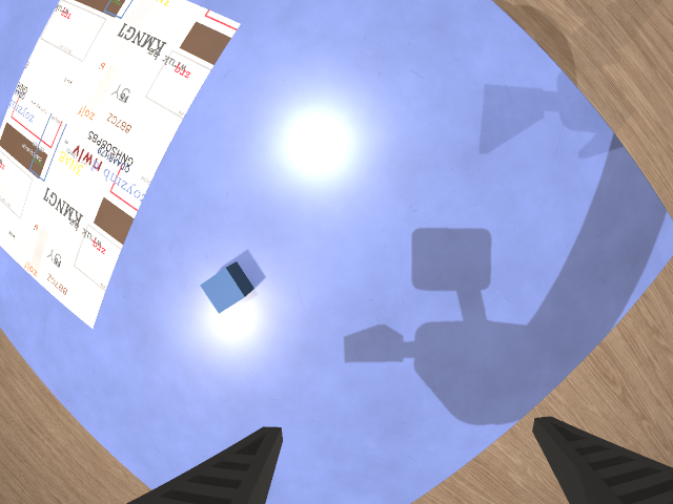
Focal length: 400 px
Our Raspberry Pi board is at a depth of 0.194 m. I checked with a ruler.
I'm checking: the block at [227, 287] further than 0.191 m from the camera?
yes
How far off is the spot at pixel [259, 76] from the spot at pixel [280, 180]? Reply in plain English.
Between the spot at pixel [280, 180] and the spot at pixel [259, 76], the distance is 0.082 m.
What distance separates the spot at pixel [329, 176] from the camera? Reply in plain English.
In camera coordinates, the spot at pixel [329, 176] has a depth of 0.288 m.
